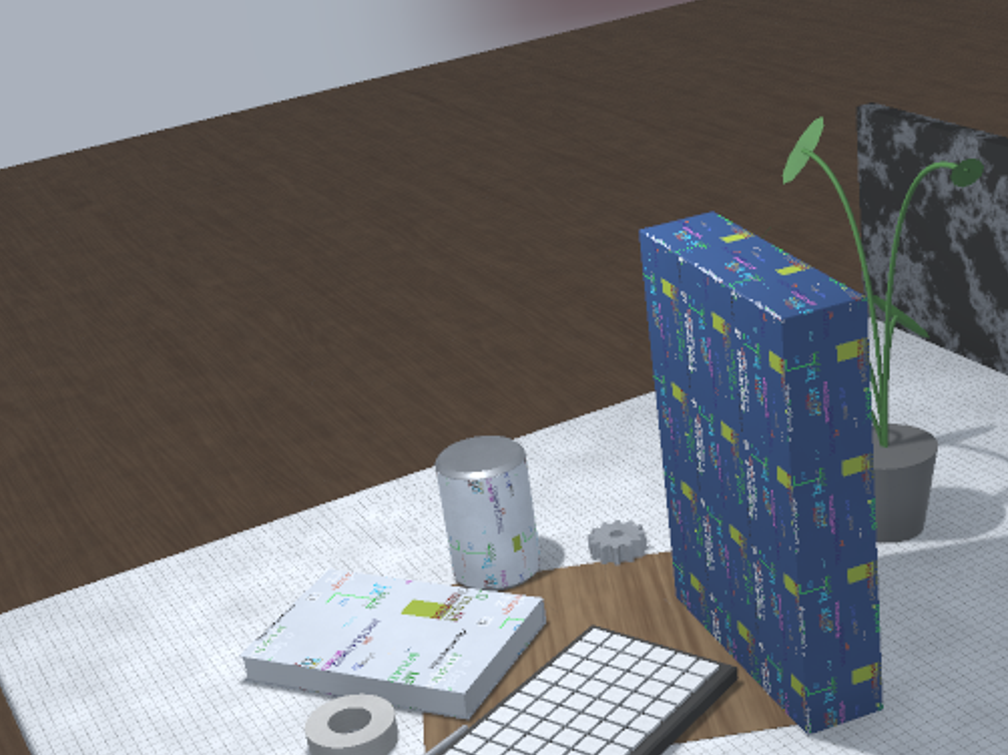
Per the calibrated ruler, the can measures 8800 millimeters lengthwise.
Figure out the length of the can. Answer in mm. About 124 millimeters, going by the photo. Is 8800 millimeters a typo?
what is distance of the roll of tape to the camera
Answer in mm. 1172 millimeters from the camera.
